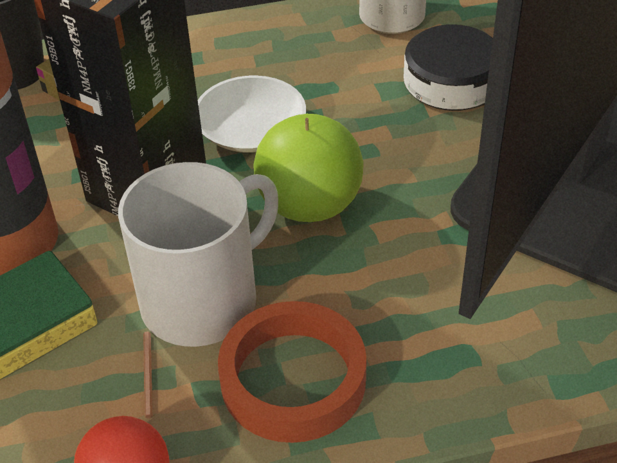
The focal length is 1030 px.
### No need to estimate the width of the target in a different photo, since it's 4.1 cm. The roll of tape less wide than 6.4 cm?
Nope

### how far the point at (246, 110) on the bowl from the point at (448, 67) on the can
Measured point to point, the point at (246, 110) on the bowl and the point at (448, 67) on the can are 17.6 cm apart.

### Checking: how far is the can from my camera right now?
The range from the camera to the can is 86.7 cm.

